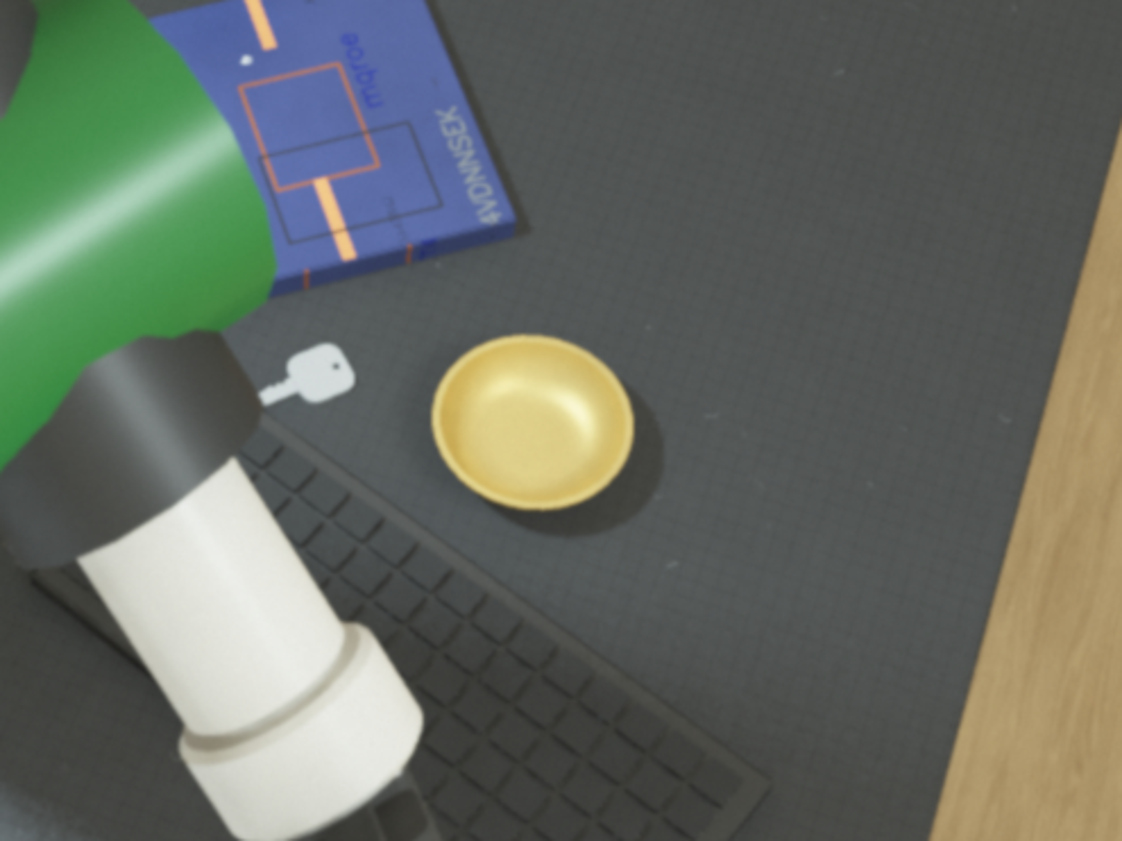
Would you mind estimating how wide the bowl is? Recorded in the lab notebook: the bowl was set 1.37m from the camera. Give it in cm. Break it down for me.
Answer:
Depth ≈ 137.0 cm (as stated)
Endpoints: (434, 422), (631, 422)
Apparent size = 631 - 434 = 197 px
Focal length ≈ 2820 px
Actual size = depth * apparent size / focal length = 137.0 * 197 / 2820 = 9.6 cm
